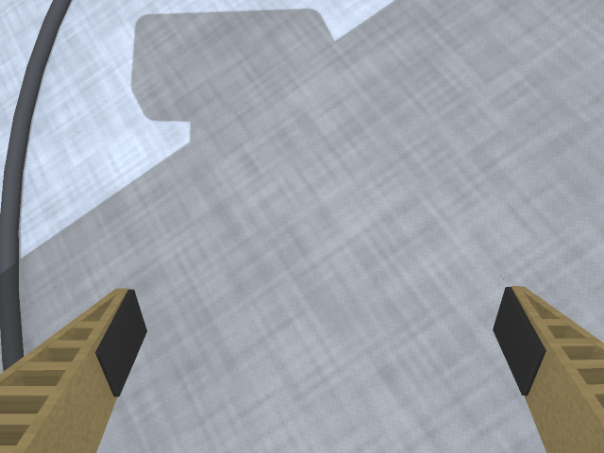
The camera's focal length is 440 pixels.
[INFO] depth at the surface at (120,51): 6 inches.
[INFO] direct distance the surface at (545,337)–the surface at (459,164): 2 inches.
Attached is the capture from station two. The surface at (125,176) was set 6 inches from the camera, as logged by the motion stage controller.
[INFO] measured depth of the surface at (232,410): 5 inches.
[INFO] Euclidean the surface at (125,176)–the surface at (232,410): 3 inches.
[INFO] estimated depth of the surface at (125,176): 6 inches.
